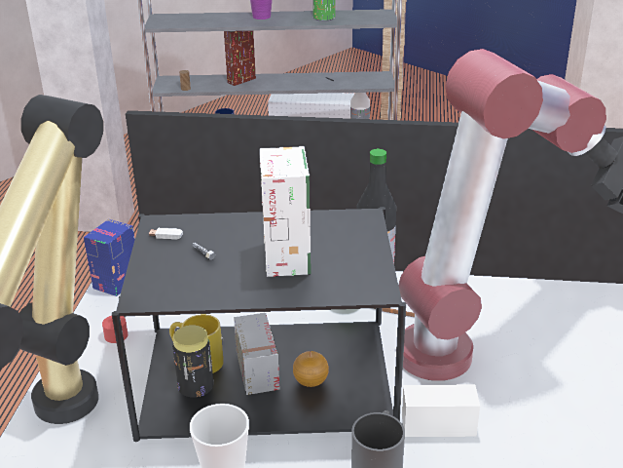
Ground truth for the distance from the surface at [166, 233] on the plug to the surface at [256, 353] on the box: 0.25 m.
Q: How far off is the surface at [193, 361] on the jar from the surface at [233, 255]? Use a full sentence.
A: The vector from the surface at [193, 361] on the jar to the surface at [233, 255] has a length of 0.19 m.
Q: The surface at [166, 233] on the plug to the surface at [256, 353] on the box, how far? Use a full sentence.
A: The straight-line distance between the surface at [166, 233] on the plug and the surface at [256, 353] on the box is 0.25 m.
